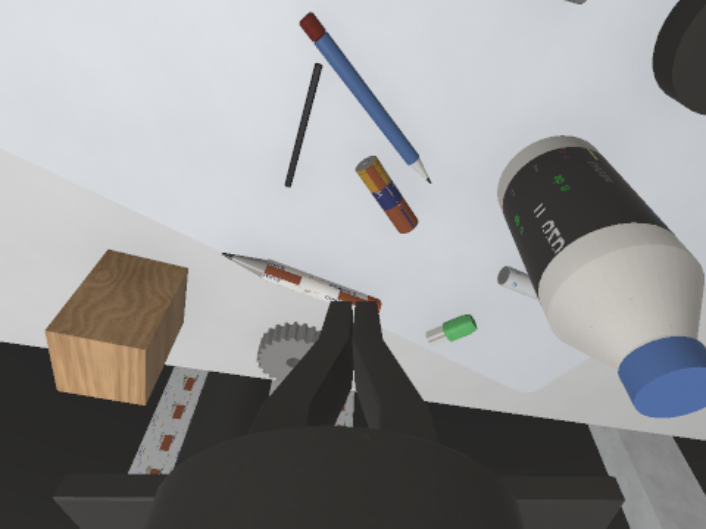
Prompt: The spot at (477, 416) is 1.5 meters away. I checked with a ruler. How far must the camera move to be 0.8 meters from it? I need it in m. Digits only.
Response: 0.7

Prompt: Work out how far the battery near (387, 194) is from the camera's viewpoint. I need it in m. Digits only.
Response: 0.194

